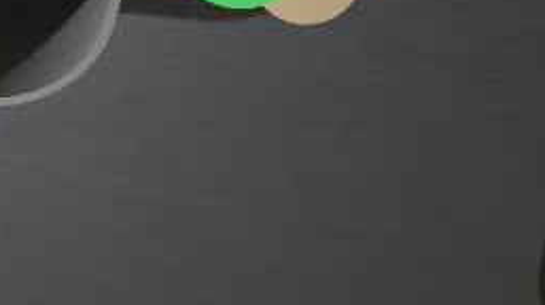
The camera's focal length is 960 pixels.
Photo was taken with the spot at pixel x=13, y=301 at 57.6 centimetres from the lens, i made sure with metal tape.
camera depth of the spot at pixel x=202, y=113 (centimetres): 50.5
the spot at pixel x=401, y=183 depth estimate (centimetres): 53
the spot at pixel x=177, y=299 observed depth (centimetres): 57.6
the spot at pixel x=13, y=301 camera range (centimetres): 57.6
